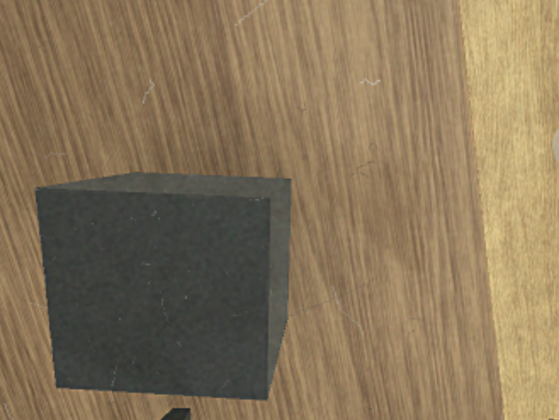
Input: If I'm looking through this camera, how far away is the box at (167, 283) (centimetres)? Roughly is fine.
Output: about 13 cm
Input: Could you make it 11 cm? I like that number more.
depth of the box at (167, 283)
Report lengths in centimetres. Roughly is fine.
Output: about 13 cm
